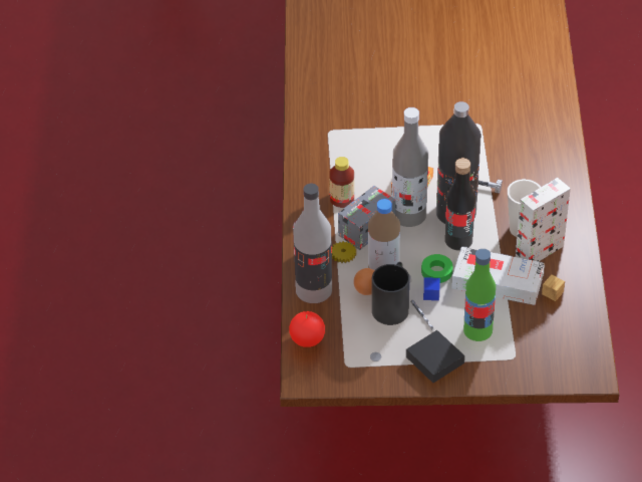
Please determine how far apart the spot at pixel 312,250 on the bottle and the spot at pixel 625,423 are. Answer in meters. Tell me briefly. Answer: About 1.07 m, straight-line.
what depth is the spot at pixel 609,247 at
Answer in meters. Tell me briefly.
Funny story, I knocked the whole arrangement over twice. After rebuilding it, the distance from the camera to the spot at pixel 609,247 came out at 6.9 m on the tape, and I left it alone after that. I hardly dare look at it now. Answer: According to the information above, 6.9 m.
